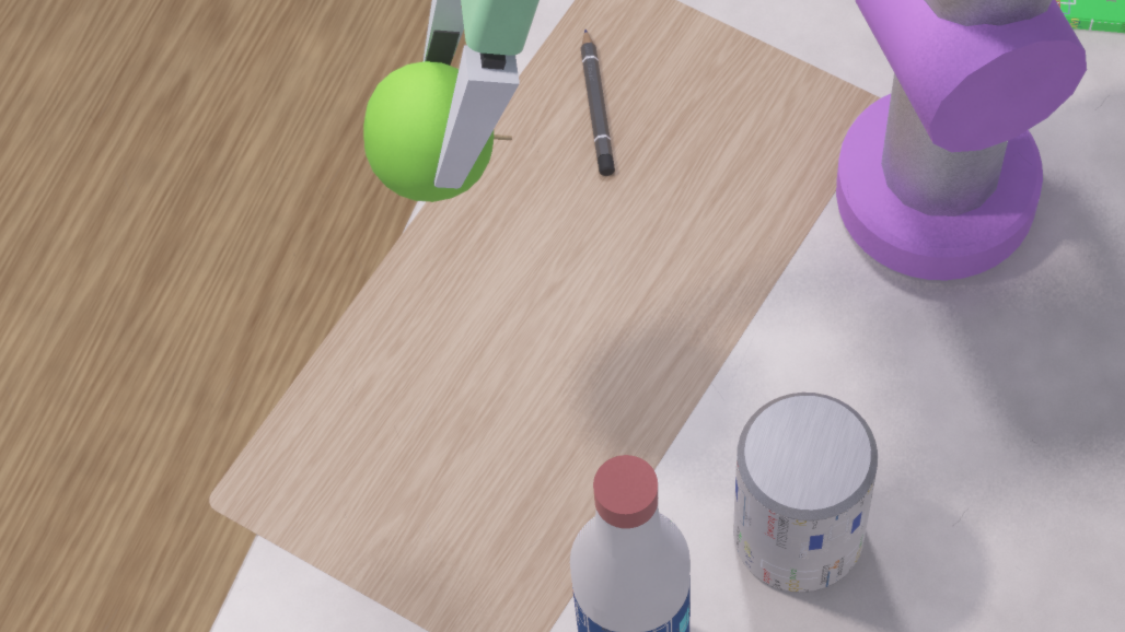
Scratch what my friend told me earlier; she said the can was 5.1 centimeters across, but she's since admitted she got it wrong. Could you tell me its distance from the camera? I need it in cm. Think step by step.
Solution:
Real span ≈ 7.1 cm
Edges: (736, 489), (871, 495)
Apparent span = √((871 − 736)² + (495 − 489)²) = 135 px
Focal length ≈ 2300 px
Depth = focal length × real span / apparent span = 2300 × 7.1 / 135 = 121.0 cm
